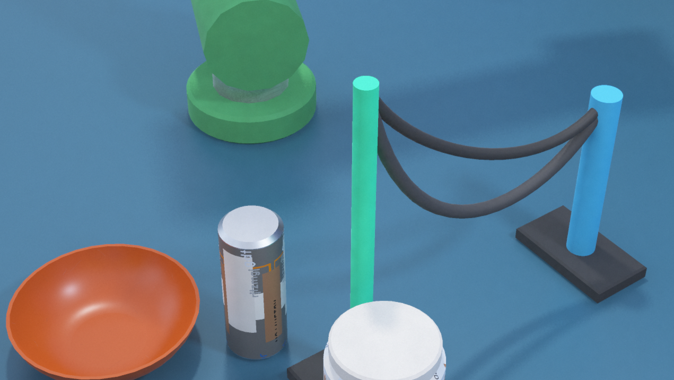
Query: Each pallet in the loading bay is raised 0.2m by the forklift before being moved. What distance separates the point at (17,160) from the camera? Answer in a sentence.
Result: It's about 1.247m away.
